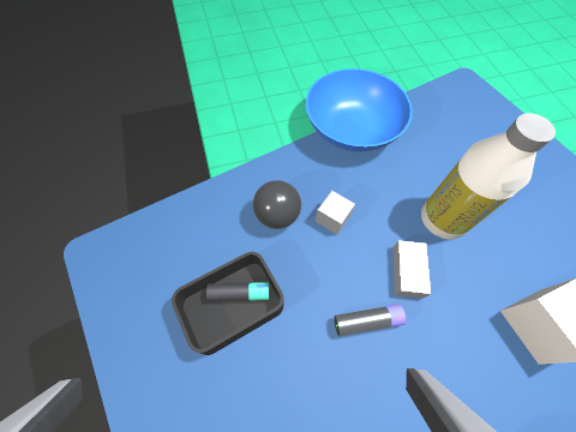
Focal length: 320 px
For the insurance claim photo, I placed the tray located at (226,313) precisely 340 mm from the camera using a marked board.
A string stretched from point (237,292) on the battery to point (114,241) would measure 167 mm.
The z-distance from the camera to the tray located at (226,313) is 340 mm.
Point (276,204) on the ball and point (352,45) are 373 mm apart.
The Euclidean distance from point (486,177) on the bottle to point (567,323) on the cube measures 150 mm.
